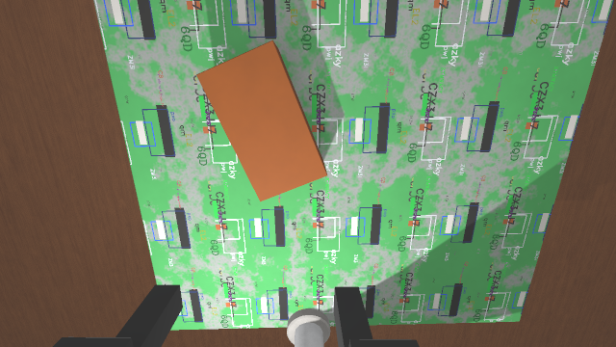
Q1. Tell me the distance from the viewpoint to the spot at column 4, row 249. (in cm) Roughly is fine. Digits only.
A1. 128

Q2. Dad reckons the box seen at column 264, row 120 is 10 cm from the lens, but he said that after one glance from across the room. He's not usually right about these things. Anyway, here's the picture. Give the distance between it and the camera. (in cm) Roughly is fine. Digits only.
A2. 36

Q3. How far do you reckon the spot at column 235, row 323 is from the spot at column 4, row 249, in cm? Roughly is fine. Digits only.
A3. 147

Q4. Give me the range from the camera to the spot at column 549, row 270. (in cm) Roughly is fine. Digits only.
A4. 138

